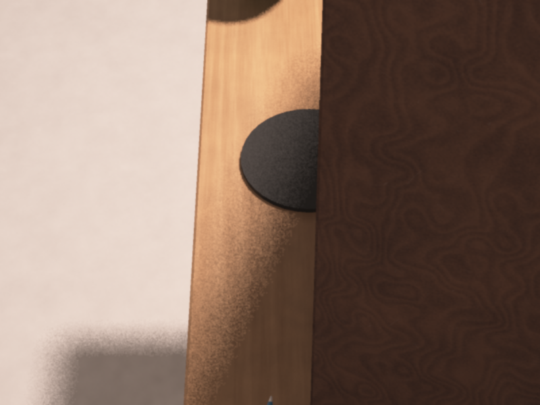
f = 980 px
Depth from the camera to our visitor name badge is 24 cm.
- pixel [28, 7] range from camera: 188.2 cm
